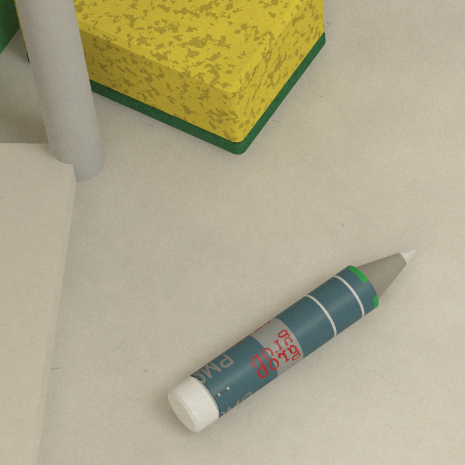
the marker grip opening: 1.6 cm.
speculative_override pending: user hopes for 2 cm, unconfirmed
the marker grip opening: 1.6 cm.
